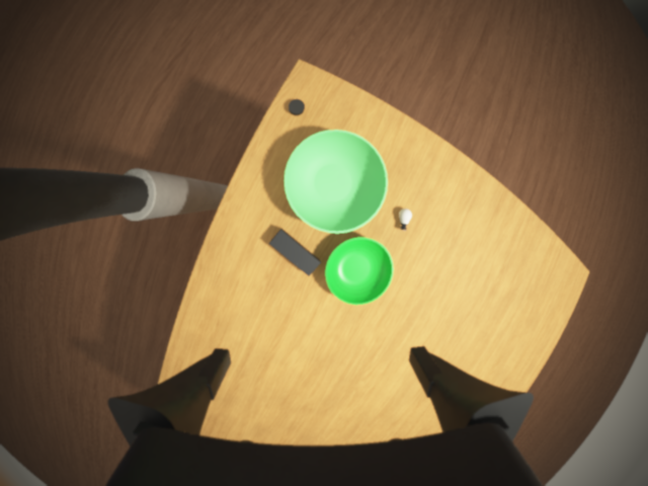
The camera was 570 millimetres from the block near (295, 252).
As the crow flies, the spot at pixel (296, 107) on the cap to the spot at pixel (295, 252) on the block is 306 millimetres.
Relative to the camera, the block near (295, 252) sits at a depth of 570 millimetres.
